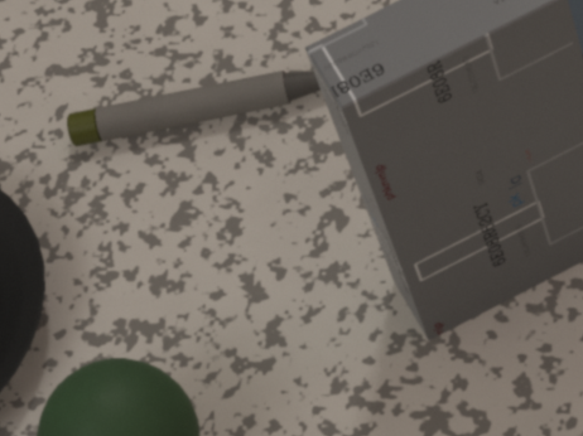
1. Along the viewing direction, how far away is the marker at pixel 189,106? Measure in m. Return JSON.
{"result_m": 1.45}
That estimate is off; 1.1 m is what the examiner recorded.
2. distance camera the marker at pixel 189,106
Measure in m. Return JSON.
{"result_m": 1.1}
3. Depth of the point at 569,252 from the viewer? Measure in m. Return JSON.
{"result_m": 1.03}
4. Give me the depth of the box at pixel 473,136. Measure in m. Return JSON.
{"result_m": 0.97}
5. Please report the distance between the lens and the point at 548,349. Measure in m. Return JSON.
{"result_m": 1.02}
